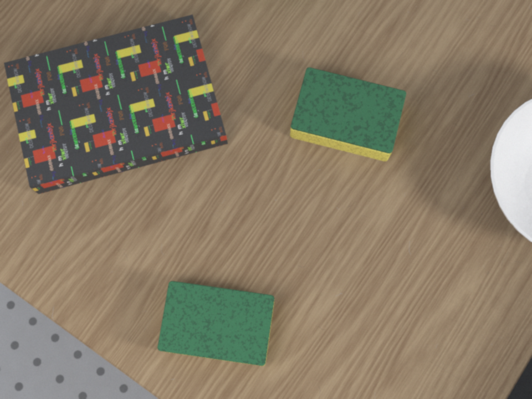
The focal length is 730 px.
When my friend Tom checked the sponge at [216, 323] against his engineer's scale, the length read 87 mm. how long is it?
87 mm
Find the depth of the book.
628 mm
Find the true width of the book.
120 mm
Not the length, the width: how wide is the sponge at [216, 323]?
56 mm
